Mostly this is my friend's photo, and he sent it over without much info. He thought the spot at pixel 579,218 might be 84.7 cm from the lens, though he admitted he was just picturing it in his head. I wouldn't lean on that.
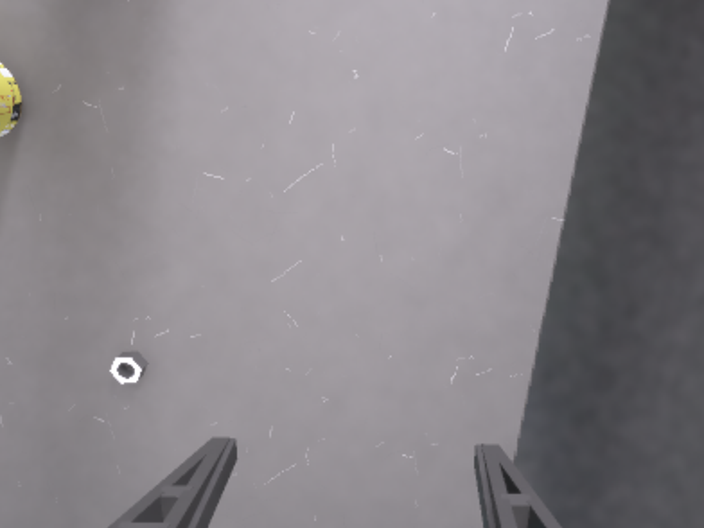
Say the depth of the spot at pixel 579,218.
Roughly 71.6 cm from the viewpoint.
